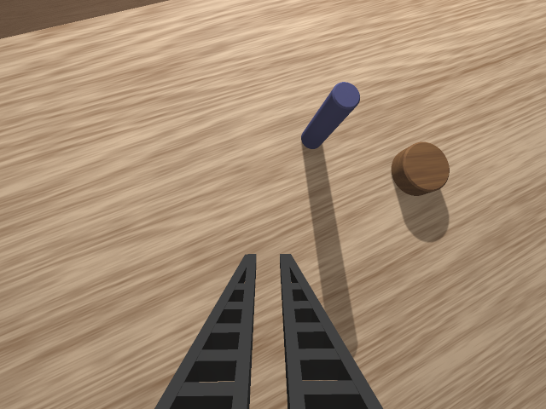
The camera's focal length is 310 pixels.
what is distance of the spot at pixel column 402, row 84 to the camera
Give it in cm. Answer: roughly 30.8 cm
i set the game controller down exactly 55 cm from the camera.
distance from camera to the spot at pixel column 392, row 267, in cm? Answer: roughly 27.2 cm
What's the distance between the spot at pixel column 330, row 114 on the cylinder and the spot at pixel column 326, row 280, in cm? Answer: roughly 13.4 cm
